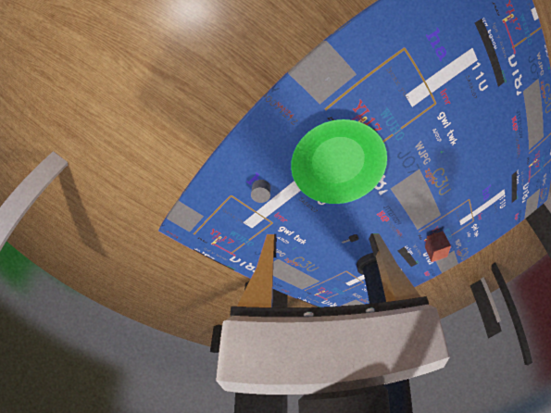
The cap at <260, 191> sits 391 mm from the camera.
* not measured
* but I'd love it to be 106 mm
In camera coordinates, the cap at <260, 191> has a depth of 391 mm.
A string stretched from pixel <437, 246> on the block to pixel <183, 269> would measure 1855 mm.
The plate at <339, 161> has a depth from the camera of 369 mm.
